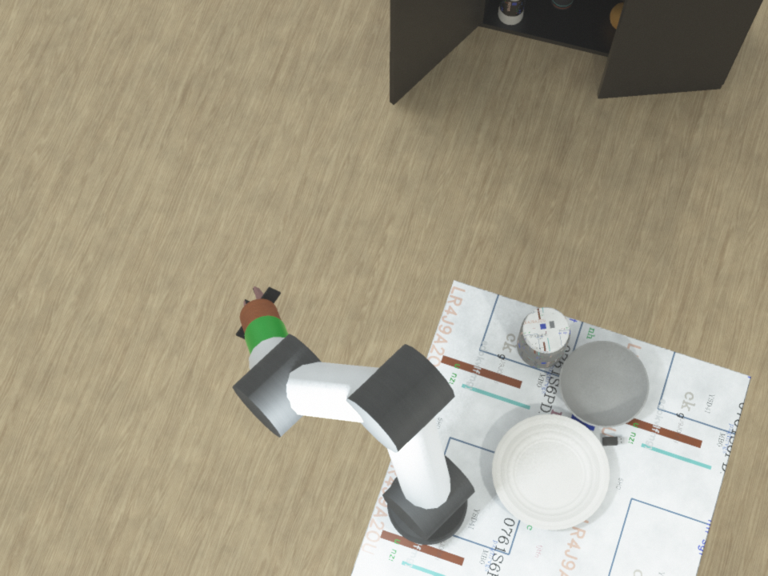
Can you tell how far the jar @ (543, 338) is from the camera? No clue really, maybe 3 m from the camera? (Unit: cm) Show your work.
Actual size ≈ 8.4 cm
Opposite edges: (520, 328), (566, 346)
Size in the image = √((566 − 520)² + (346 − 328)²) = 49 px
Focal length ≈ 1510 px
Distance = focal length × actual size / size in the image = 1510 × 8.4 / 49 = 258.9 cm
